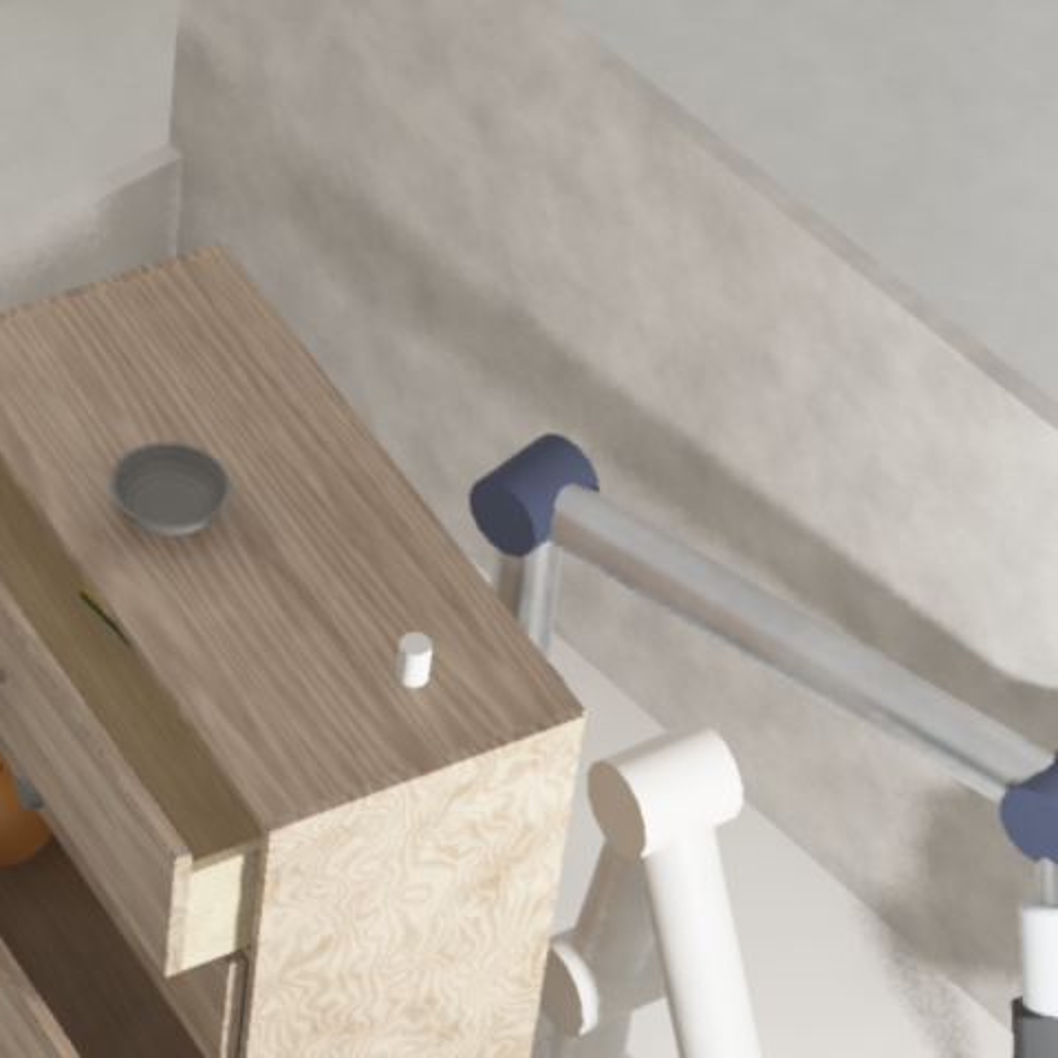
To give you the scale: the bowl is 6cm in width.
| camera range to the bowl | 288cm |
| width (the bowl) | 6cm |
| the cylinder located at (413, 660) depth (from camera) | 278cm |
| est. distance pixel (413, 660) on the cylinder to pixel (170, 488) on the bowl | 17cm |
